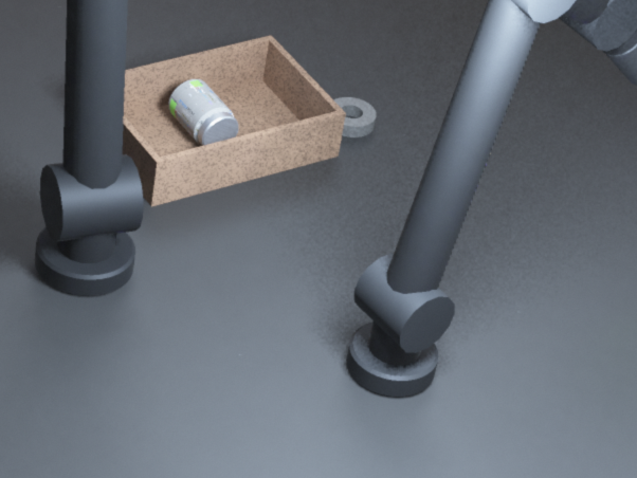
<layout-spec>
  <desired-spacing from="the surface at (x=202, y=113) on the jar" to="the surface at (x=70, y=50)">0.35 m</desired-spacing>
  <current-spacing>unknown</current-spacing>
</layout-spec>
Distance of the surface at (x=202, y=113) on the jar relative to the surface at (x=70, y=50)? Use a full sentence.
The straight-line distance between the surface at (x=202, y=113) on the jar and the surface at (x=70, y=50) is 0.42 m.
